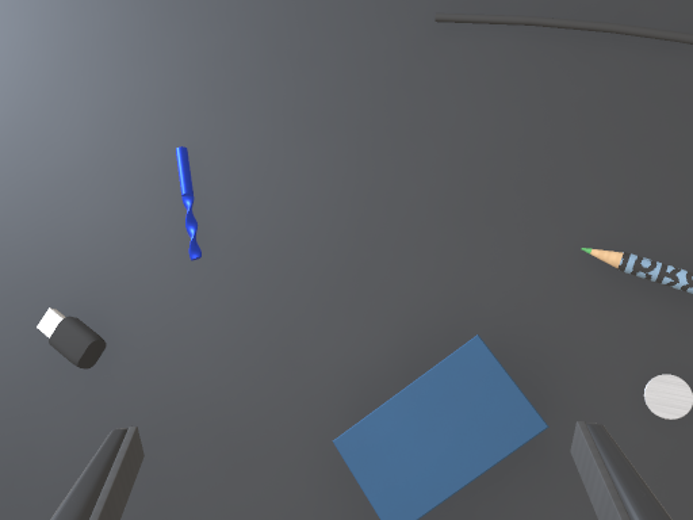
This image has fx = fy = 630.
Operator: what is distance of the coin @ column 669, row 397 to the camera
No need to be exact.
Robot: It's about 27 centimeters away.
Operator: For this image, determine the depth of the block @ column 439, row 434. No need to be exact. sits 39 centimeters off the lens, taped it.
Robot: The stated value is 39 centimeters.
